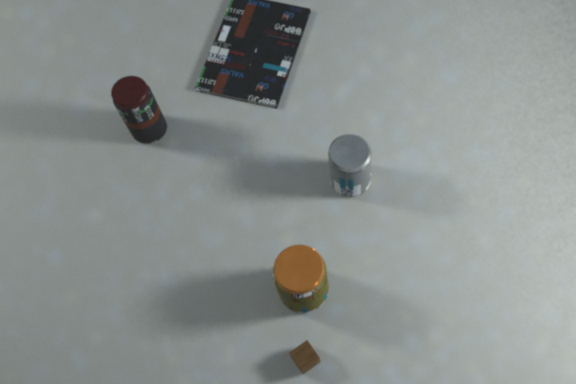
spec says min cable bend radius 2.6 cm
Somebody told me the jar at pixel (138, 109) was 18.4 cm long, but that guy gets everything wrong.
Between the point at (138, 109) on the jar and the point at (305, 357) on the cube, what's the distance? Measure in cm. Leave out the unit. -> 51.3
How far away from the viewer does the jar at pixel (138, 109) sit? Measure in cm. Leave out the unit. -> 125.1
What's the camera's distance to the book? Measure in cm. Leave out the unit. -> 143.4
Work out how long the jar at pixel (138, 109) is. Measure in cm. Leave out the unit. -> 13.7
